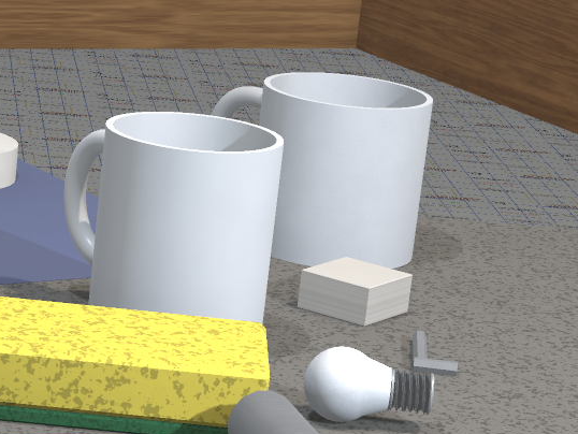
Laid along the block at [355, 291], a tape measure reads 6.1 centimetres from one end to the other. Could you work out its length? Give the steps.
Actual size ≈ 6.1 cm (from the question)
There's nothing to calculate: the length is 6.1 cm.
